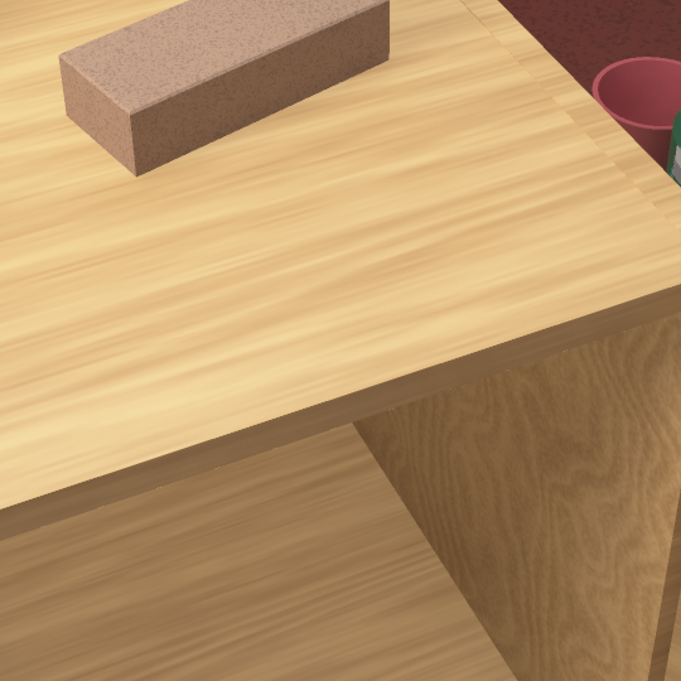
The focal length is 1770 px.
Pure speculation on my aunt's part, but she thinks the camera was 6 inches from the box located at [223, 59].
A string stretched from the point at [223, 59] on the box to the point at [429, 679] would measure 13 inches.
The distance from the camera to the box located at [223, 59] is 22 inches.
